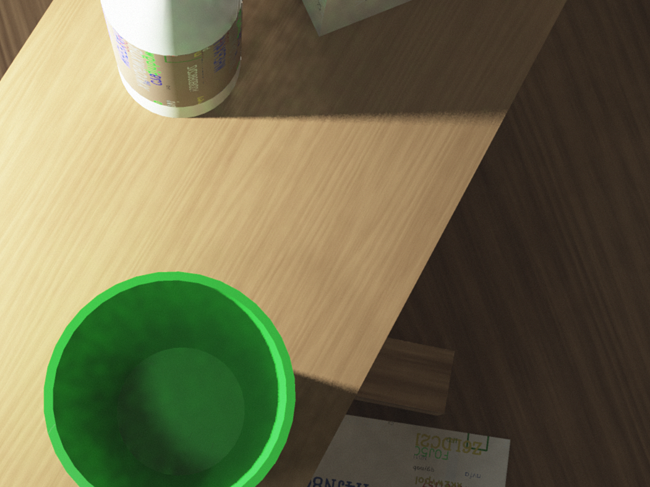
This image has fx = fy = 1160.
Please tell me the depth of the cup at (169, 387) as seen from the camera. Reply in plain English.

Looks like 47 cm.

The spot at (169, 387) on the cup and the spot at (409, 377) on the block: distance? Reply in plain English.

approx 45.9 cm

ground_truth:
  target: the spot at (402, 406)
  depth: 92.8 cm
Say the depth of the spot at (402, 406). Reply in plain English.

The answer is 92.8 cm.

